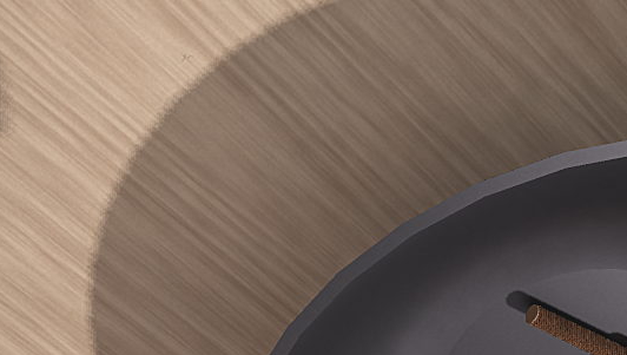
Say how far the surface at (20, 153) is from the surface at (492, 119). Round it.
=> 10 centimeters
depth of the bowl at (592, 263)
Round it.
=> 21 centimeters
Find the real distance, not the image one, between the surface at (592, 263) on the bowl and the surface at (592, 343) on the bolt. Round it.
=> 2 centimeters
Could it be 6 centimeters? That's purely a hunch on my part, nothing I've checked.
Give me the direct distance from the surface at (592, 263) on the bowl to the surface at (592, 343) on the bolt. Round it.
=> 2 centimeters
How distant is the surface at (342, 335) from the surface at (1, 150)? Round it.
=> 8 centimeters
